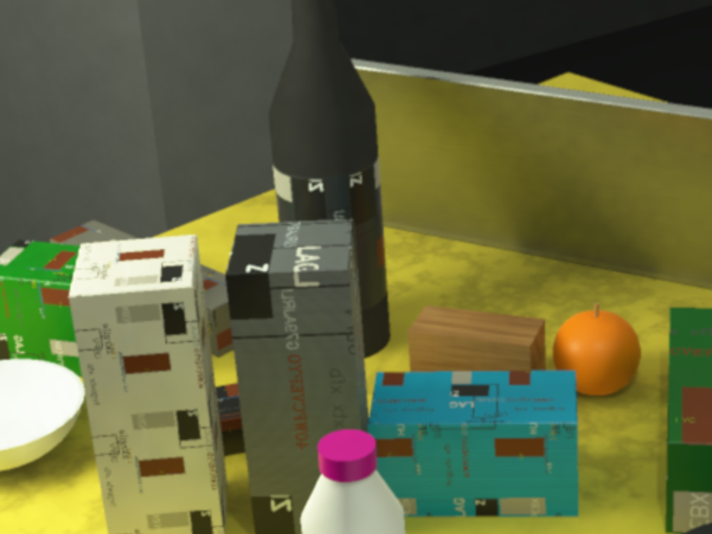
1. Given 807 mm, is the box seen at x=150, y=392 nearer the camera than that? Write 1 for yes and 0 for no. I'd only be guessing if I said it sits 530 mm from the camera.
0
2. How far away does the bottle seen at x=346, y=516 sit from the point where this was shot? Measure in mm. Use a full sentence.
Measured from the camera, the bottle seen at x=346, y=516 is 852 mm away.
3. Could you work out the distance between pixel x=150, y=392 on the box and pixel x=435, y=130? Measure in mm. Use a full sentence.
In the real scene, pixel x=150, y=392 on the box and pixel x=435, y=130 are separated by 380 mm, point to point.
